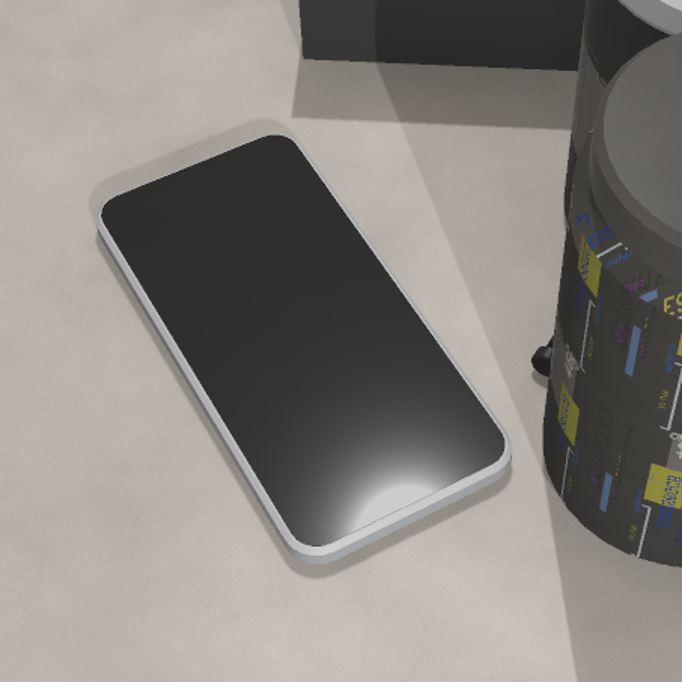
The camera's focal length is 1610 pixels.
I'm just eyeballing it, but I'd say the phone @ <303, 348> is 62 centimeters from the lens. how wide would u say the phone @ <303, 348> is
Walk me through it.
Distance: about 47.2 cm
Opposite edges: (199, 401), (398, 282)
Span in pixels = sqrt((398 - 199)^2 + (401 - 282)^2) = 232 px
True span = distance * span in pixels / focal length = 47.2 * 232 / 1610 = 6.8 cm
